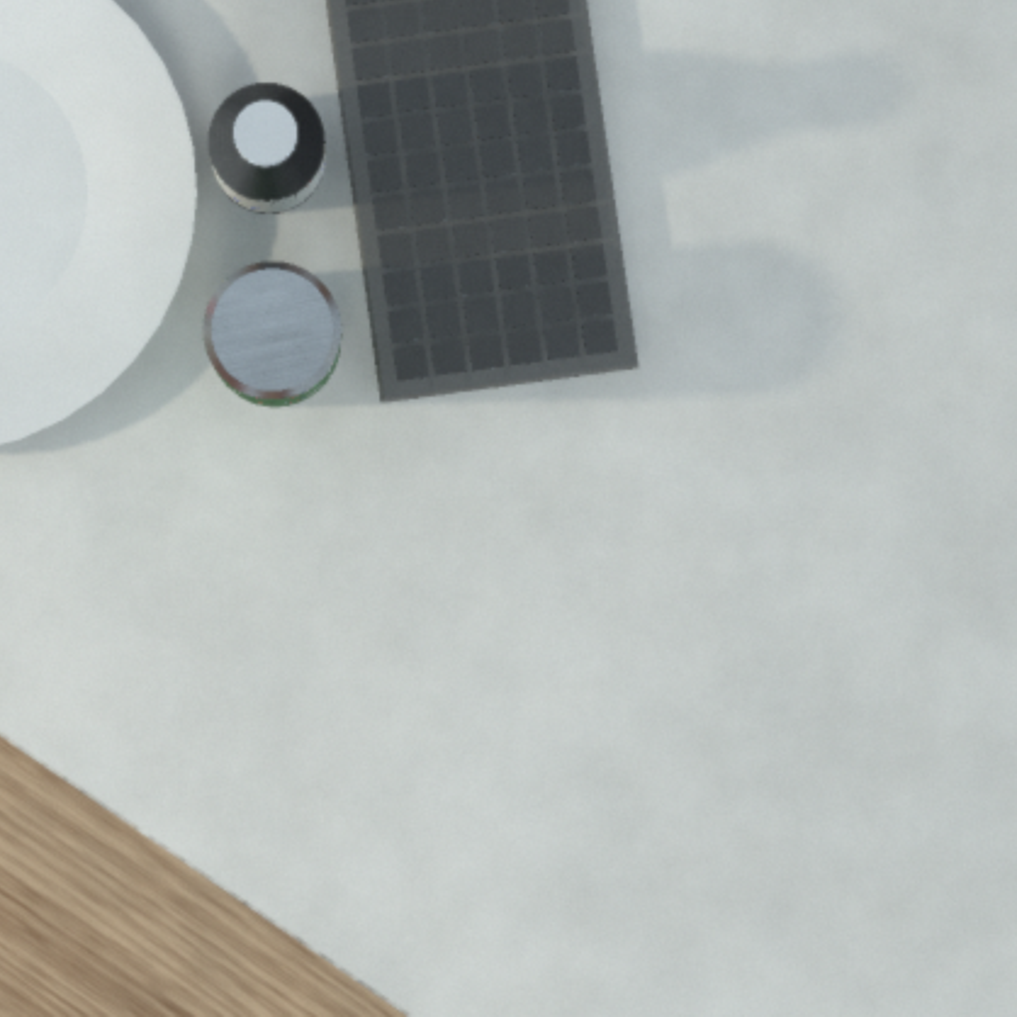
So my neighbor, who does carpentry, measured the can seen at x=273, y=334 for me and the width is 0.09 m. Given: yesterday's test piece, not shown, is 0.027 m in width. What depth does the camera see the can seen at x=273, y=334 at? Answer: 3.03 m
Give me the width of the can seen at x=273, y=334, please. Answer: 0.09 m
